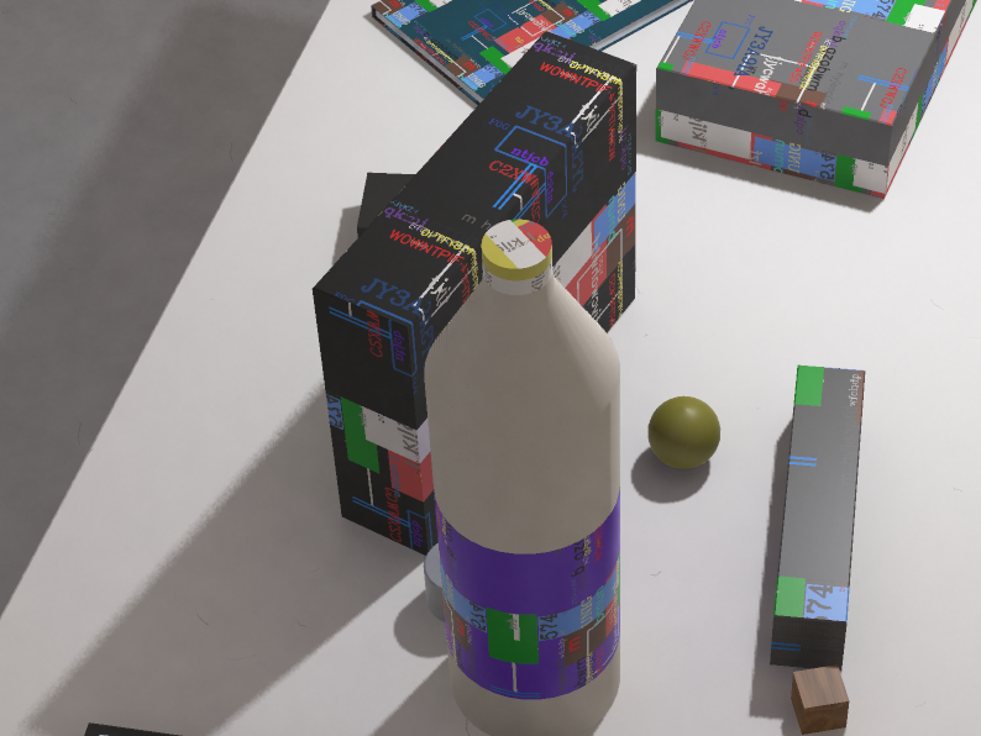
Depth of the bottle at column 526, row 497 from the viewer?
116.7 centimeters
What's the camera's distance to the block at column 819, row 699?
130.1 centimeters
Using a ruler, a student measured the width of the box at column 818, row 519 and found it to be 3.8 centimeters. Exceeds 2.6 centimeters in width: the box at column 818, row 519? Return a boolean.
True
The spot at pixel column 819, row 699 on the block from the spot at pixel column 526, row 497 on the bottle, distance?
23.4 centimeters
